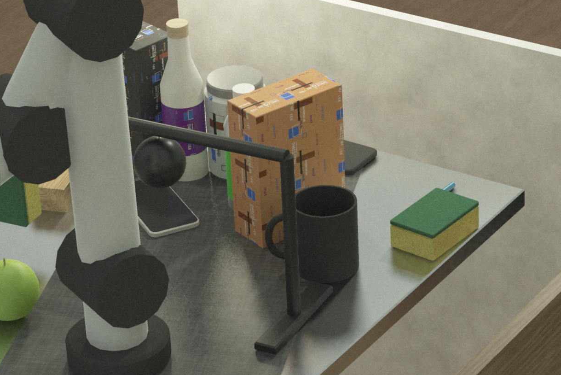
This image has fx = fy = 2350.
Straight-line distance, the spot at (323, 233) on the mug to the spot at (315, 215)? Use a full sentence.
The vector from the spot at (323, 233) on the mug to the spot at (315, 215) has a length of 0.08m.
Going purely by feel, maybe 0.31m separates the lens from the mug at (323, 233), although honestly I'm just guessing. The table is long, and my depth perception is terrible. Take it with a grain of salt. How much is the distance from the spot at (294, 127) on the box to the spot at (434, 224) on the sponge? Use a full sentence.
A string stretched from the spot at (294, 127) on the box to the spot at (434, 224) on the sponge would measure 0.22m.
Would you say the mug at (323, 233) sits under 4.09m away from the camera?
yes
